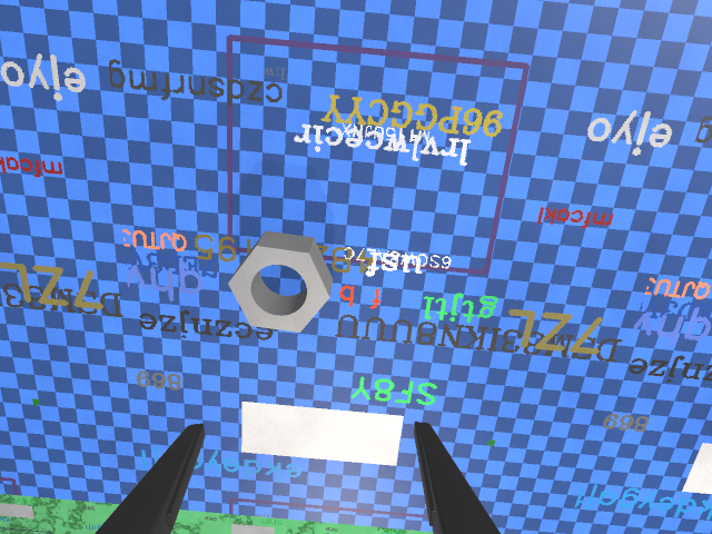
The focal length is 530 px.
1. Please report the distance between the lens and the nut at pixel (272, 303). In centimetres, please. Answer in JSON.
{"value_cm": 24.1}
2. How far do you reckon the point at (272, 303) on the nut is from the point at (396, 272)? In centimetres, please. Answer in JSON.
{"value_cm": 5.9}
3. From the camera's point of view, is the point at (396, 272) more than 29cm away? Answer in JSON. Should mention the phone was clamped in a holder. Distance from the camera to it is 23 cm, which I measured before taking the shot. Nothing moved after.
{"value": false}
